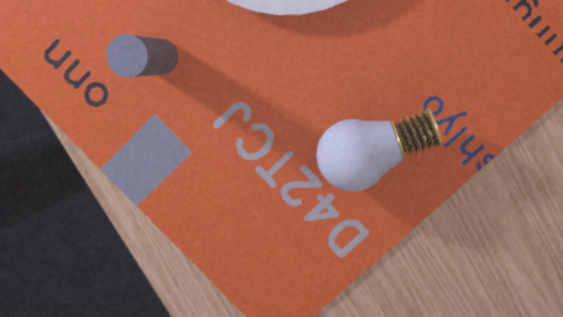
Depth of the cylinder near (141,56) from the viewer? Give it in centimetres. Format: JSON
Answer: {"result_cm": 34}
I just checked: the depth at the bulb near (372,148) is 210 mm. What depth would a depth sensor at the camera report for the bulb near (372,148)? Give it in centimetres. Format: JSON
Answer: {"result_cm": 21}
